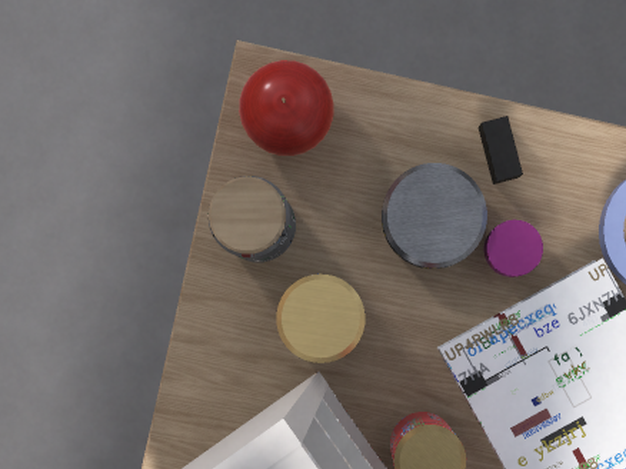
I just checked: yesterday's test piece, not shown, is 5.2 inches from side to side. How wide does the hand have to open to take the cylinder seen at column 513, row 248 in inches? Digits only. 1.8
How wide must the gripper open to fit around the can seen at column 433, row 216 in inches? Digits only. 3.3
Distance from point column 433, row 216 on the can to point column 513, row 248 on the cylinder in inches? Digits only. 2.8
